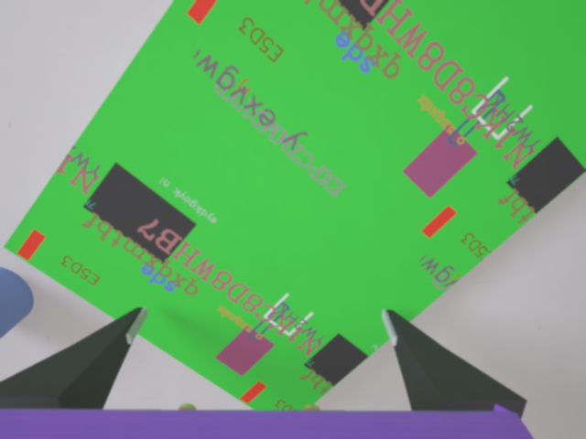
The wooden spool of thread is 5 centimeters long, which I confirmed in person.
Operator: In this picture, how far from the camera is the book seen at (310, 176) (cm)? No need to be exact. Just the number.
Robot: 16
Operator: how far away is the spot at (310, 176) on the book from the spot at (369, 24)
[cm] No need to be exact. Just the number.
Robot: 6
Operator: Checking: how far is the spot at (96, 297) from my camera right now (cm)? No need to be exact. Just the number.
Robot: 17
